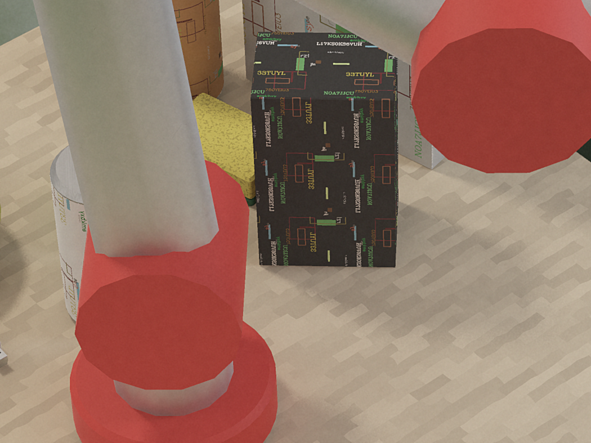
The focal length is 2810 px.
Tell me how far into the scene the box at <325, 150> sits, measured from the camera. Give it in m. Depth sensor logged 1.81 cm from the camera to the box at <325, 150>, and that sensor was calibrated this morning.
That 1.81 cm doesn't fit this picture. I'd estimate 1.81 m.
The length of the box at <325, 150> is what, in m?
0.16 m
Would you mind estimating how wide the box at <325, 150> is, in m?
0.09 m
